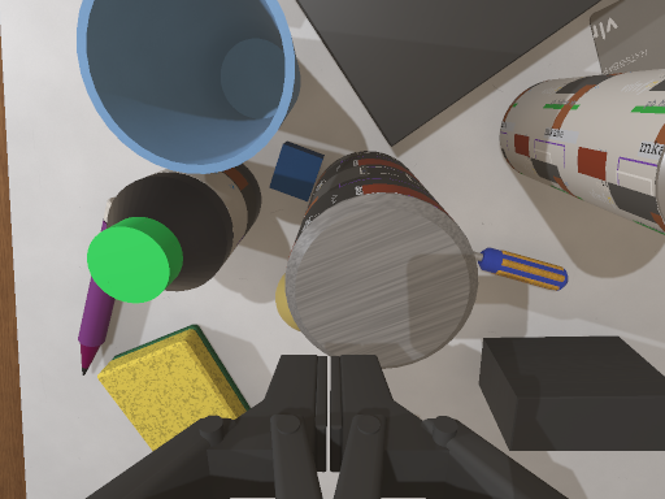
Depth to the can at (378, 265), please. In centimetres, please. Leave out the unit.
13.4
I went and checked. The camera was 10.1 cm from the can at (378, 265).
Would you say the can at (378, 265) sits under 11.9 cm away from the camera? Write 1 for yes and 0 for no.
1
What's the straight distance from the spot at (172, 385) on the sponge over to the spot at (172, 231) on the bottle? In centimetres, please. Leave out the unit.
11.8
